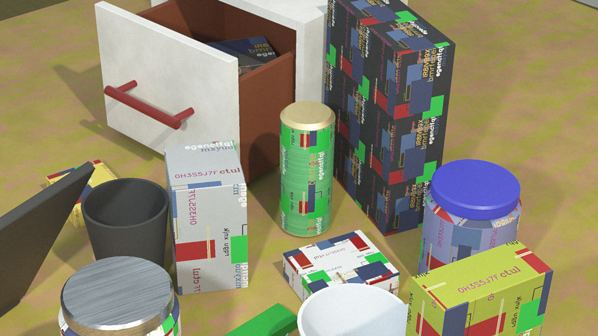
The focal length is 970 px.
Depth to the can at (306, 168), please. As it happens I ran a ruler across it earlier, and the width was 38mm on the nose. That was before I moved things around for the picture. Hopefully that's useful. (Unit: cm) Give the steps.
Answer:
Physical size = 3.8 cm, as given
Opposite edges: (280, 169), (333, 169)
Size in the image = 333 - 280 = 53 px
Depth = focal length * physical size / size in the image = 970 * 3.8 / 53 = 69.5 cm
